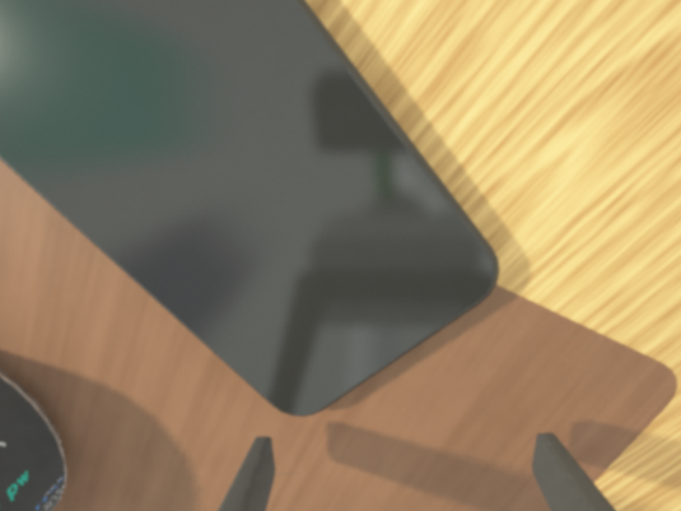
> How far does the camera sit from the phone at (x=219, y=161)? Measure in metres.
about 0.09 m
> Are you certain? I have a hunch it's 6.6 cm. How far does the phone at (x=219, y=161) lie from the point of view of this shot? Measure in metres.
about 0.09 m
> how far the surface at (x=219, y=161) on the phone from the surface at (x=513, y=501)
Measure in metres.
about 0.143 m
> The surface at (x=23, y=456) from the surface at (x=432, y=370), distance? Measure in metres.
about 0.123 m
